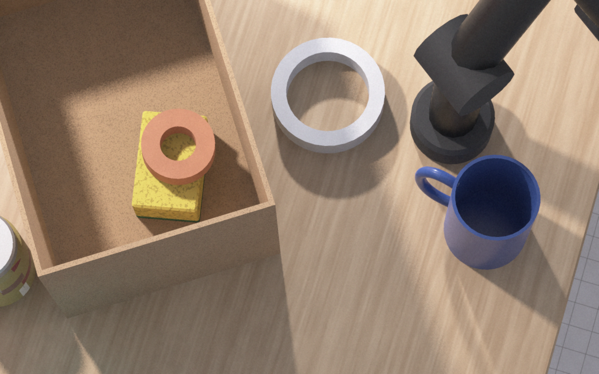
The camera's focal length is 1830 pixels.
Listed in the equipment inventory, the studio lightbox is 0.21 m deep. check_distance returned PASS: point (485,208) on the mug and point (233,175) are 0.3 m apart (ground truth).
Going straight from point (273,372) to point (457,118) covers 0.4 m.
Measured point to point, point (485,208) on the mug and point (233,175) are 0.3 m apart.
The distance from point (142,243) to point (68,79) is 0.4 m.
